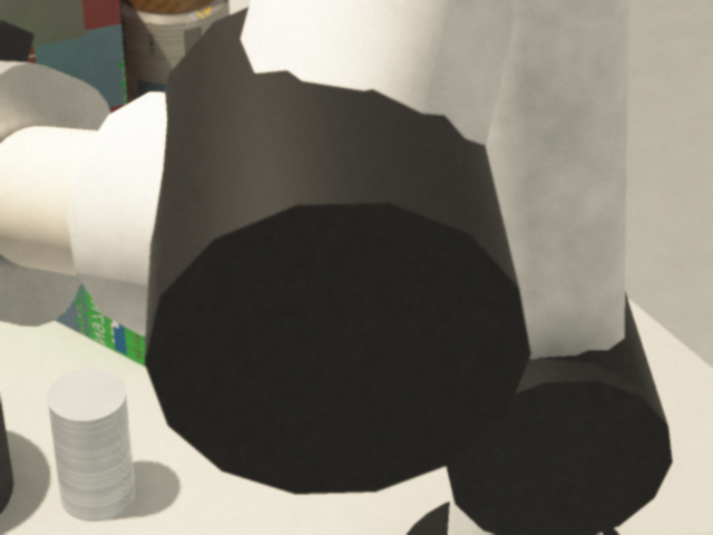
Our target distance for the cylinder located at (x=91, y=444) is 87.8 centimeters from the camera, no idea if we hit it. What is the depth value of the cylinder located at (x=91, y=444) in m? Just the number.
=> 0.885
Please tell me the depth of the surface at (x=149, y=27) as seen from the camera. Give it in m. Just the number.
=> 1.139
